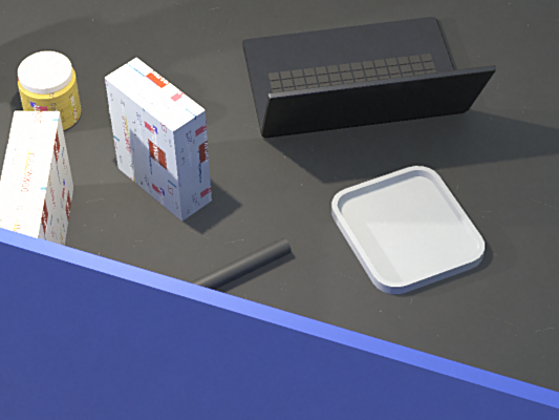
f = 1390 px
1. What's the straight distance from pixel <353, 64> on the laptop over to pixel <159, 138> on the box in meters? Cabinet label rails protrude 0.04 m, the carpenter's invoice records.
0.43
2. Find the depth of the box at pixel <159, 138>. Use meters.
1.95
